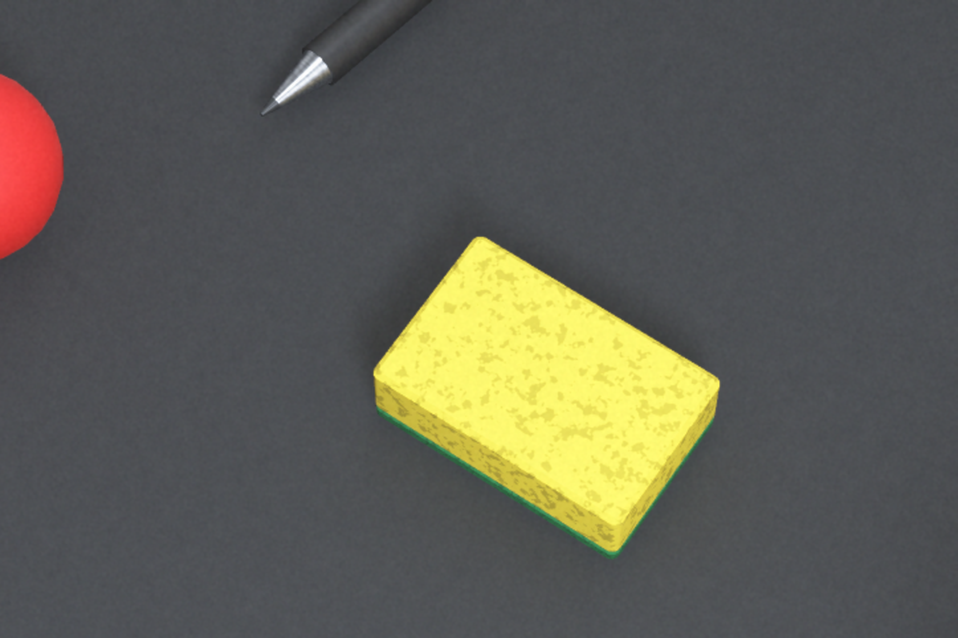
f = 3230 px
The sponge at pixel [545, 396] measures 72 millimeters across.
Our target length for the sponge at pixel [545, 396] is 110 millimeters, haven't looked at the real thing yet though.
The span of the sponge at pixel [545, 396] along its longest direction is 105 millimeters.
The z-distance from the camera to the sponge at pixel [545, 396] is 1101 millimeters.
